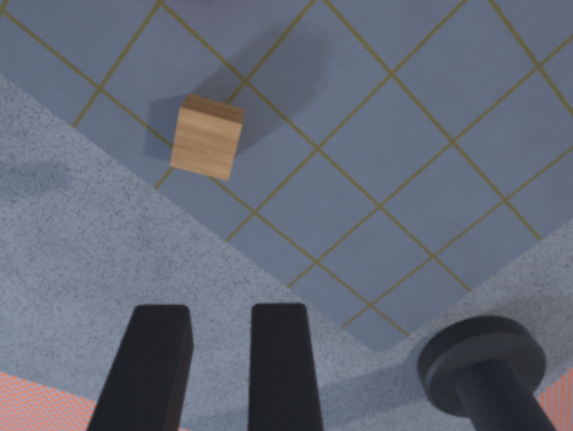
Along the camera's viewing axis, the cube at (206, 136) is 9 inches out.
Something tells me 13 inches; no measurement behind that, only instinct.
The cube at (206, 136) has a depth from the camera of 9 inches.
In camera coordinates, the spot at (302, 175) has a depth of 10 inches.
